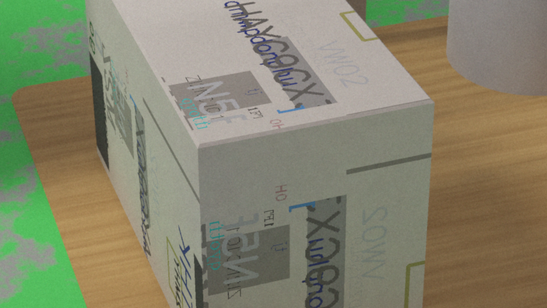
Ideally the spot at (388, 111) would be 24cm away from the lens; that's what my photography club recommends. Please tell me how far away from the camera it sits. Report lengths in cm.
The camera is 39.5 centimeters from the spot at (388, 111).
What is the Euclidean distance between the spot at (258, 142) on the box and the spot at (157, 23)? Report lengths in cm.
approx 6.6 centimeters
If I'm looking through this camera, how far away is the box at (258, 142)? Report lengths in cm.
Roughly 38.6 centimeters.
